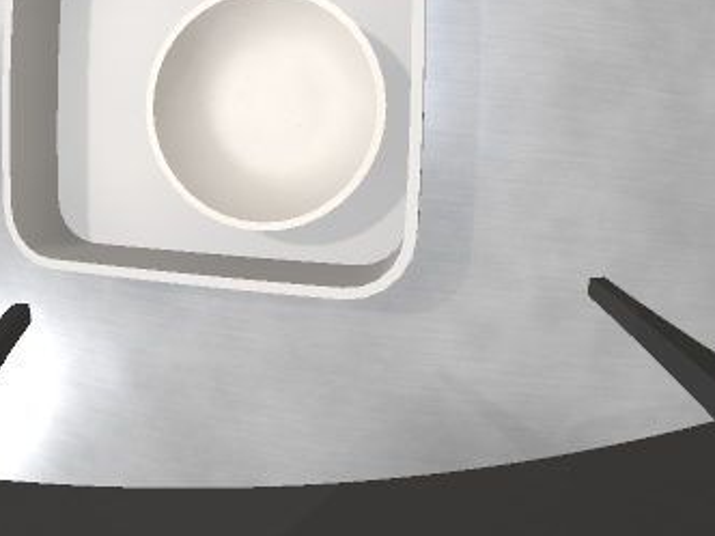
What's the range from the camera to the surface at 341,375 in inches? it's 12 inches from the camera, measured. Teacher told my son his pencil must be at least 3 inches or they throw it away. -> 12 inches
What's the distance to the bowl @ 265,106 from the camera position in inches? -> 11 inches
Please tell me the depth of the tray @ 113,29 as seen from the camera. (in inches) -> 11 inches
